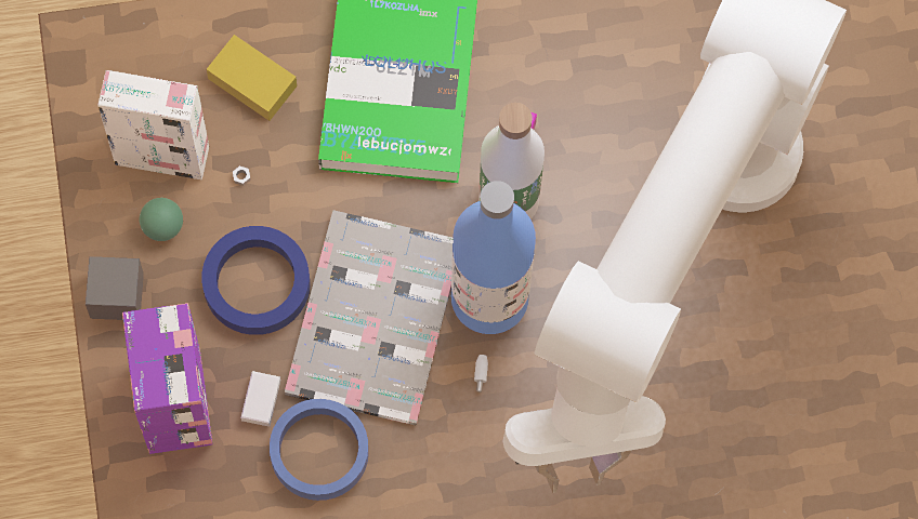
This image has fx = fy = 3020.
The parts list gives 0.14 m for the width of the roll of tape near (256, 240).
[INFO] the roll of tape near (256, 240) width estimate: 0.14 m
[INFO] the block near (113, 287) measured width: 0.07 m
